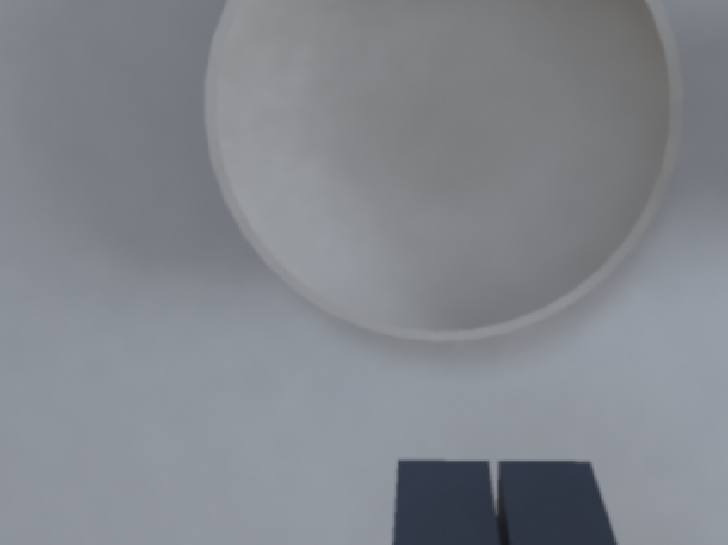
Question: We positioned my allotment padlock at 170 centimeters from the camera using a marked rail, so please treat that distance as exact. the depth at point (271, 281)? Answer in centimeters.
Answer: 25.3

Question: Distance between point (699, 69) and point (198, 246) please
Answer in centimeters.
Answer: 16.1

